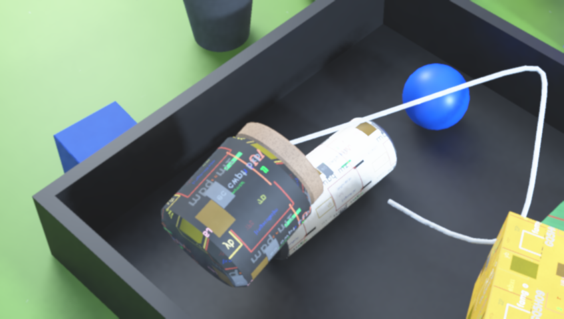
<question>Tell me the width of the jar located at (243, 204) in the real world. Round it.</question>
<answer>8 cm</answer>
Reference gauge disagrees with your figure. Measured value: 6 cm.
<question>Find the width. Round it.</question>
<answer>6 cm</answer>
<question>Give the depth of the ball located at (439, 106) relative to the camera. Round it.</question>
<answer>66 cm</answer>
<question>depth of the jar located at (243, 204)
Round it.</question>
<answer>53 cm</answer>
